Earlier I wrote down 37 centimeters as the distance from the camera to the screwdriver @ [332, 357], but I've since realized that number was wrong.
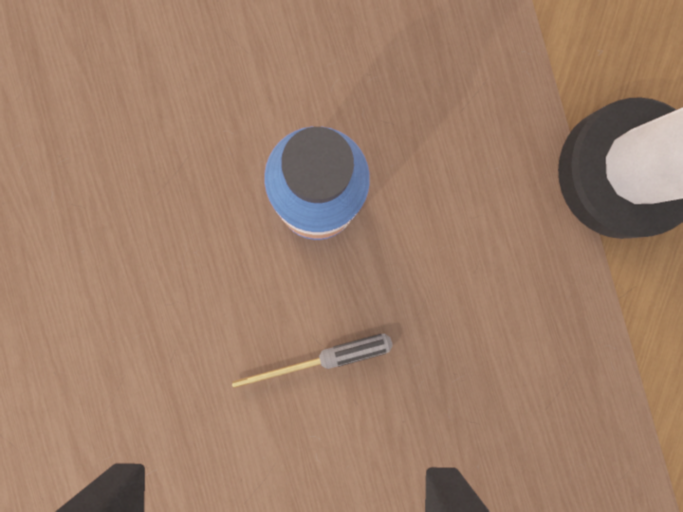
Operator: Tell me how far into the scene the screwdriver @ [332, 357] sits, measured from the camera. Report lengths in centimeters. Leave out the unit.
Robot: 29.5
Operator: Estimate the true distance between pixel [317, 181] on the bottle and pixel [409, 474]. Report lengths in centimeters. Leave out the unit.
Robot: 21.4
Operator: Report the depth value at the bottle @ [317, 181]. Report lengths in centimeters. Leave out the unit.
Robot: 19.4
